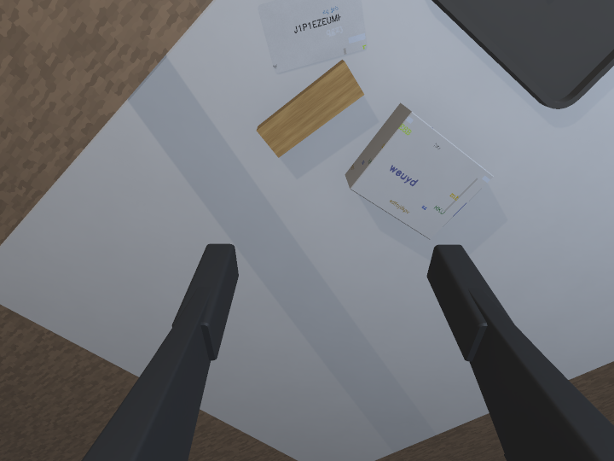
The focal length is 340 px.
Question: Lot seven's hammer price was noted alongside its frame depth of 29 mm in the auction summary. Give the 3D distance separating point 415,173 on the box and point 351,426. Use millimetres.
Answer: approx 532 mm

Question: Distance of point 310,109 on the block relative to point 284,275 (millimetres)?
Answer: About 215 mm apart.

